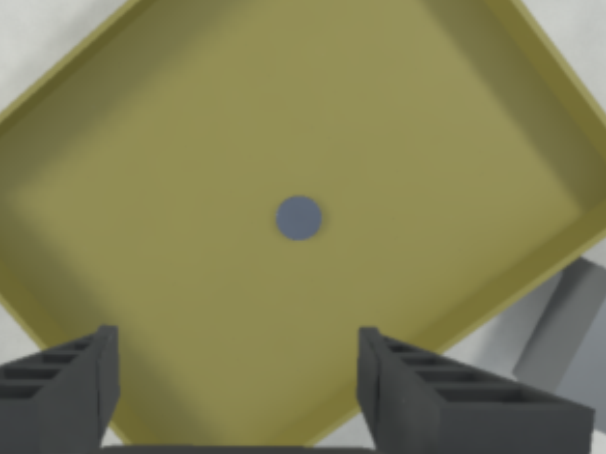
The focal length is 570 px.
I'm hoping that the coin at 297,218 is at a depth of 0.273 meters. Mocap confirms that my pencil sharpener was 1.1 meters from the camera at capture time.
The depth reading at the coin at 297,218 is 0.293 meters.
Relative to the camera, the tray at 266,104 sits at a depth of 0.281 meters.
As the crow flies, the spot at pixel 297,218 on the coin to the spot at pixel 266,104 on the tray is 0.06 meters.
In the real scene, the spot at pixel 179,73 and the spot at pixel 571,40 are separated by 0.191 meters, point to point.
